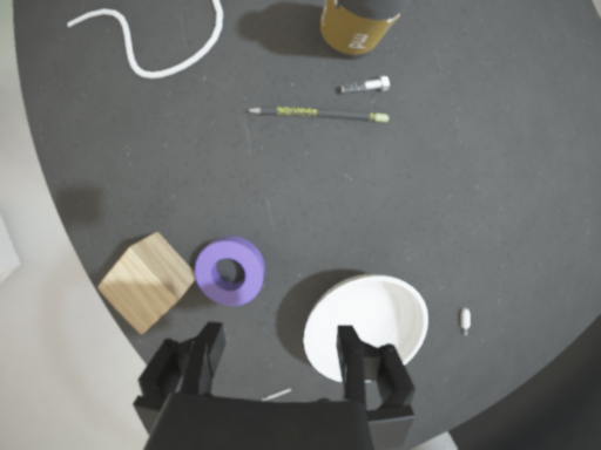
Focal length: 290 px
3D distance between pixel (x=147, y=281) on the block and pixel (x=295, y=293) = 13.8 cm
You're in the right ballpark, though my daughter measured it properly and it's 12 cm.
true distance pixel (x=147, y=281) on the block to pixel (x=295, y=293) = 12 cm
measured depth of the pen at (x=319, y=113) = 20.6 cm
